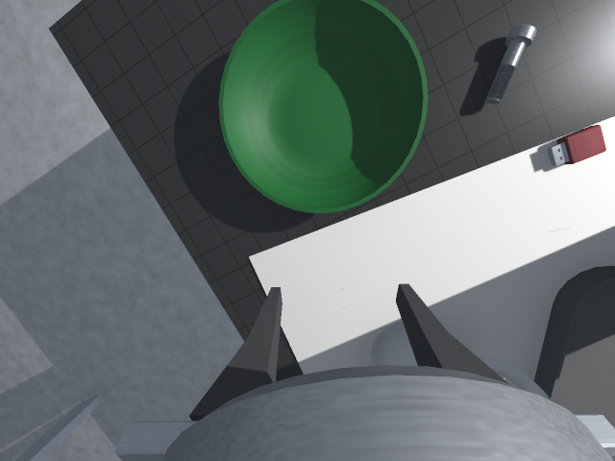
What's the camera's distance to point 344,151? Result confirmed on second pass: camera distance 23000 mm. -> 23000 mm can't be right. It looks like about 209 mm.
